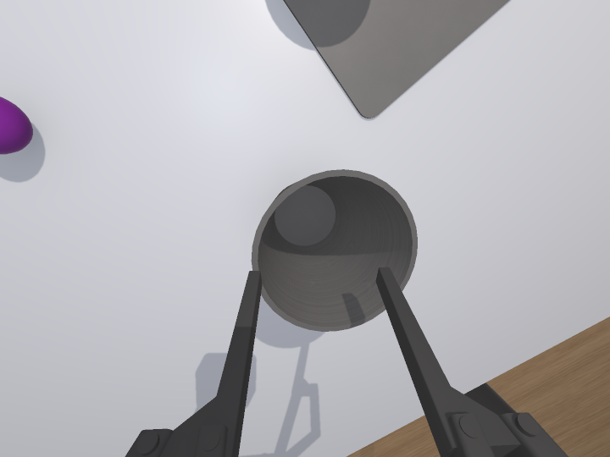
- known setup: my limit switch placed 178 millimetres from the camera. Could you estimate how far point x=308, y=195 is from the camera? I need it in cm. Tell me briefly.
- 22 centimeters, roughly.
